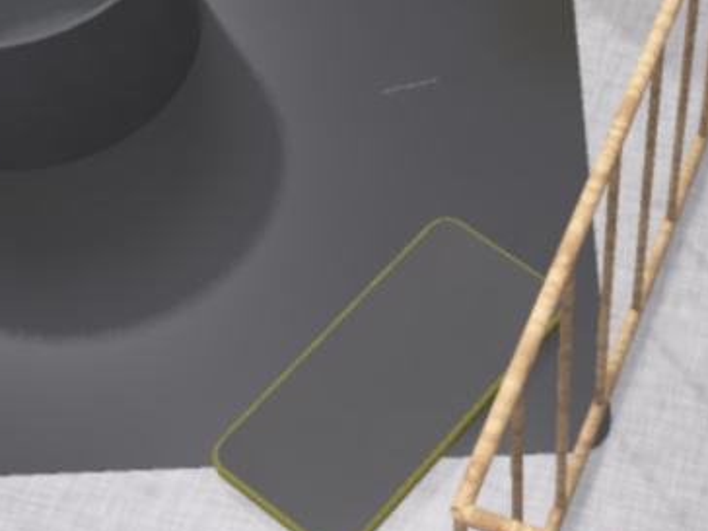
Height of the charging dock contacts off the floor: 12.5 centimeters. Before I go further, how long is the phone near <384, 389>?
Around 15.9 centimeters, longest side.

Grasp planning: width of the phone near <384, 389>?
Probably around 7.6 centimeters.

